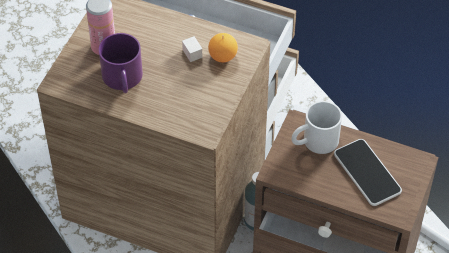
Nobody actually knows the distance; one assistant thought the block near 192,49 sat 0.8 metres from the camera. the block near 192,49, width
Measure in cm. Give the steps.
Distance from the camera ≈ 251.2 cm
Opposite edges: (185, 53), (199, 44)
Apparent size = √((199 - 185)² + (53 - 44)²) = 17 px
Focal length ≈ 1200 px
Real size = distance from the camera × apparent size / focal length = 251.2 × 17 / 1200 = 3.6 cm
